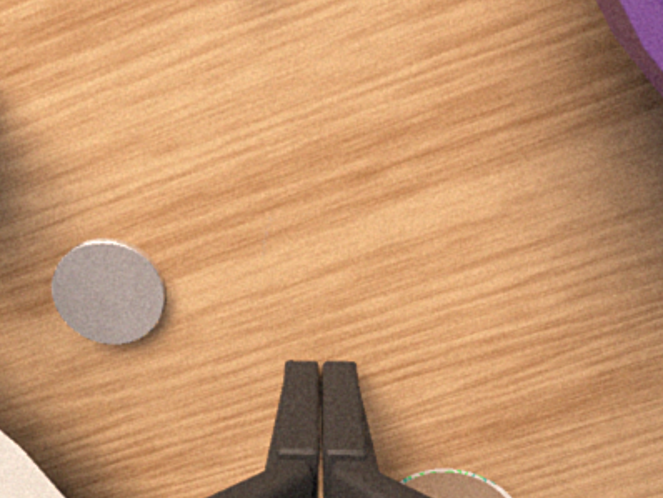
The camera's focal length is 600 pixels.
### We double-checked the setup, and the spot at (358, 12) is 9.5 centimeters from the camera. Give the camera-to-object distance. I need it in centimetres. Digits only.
9.5

